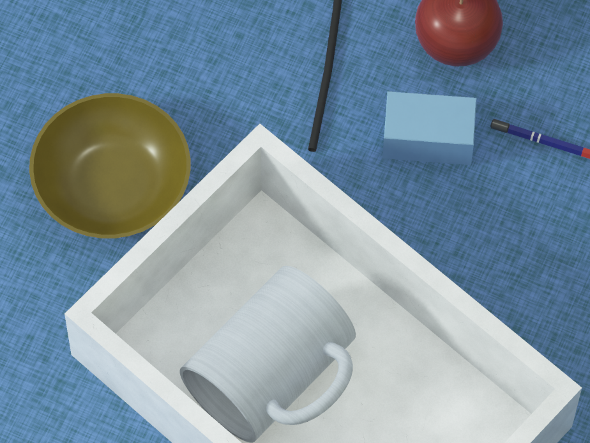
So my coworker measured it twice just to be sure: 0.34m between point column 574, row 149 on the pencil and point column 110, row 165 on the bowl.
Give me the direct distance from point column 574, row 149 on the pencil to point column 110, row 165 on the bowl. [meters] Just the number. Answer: 0.34
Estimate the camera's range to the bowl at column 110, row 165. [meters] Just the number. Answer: 2.15
